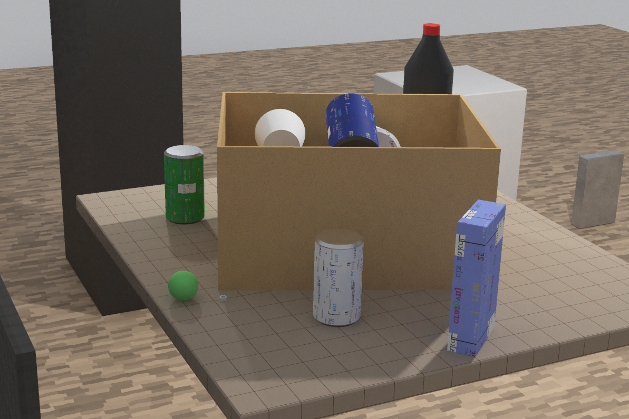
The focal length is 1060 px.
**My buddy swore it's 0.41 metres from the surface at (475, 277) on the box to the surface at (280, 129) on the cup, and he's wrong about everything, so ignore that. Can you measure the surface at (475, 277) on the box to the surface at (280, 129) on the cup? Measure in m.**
0.43

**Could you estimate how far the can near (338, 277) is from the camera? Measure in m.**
1.42

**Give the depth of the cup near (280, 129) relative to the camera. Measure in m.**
1.62

